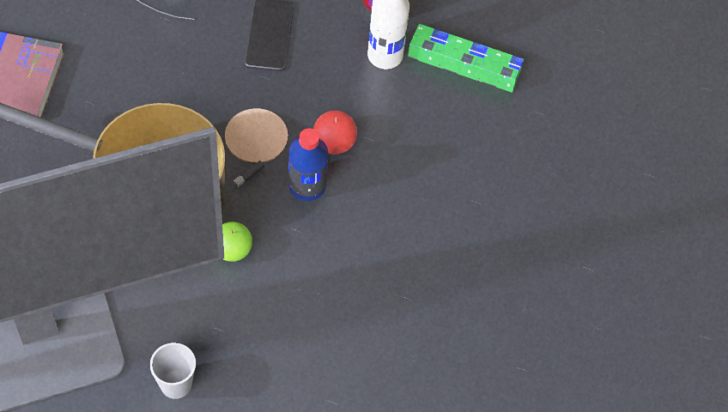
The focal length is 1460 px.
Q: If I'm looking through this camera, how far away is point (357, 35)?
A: Around 8.2 feet
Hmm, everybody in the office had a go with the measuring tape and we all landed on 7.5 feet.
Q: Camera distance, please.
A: 7.5 feet
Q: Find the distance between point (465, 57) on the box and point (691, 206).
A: Around 1.3 feet
